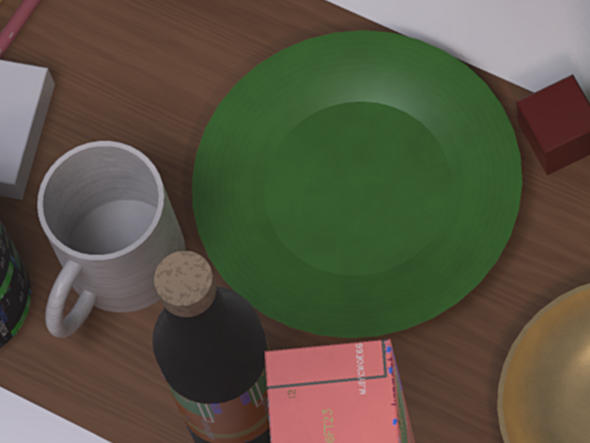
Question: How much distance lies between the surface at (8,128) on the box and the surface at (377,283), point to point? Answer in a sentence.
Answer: The distance from the surface at (8,128) on the box to the surface at (377,283) is 0.24 metres.

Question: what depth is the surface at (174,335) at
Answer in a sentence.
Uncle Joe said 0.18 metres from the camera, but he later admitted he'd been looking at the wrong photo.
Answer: The surface at (174,335) is at a depth of 1.63 metres.

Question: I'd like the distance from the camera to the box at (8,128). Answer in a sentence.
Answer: The scene depth at the box at (8,128) is 1.85 metres.

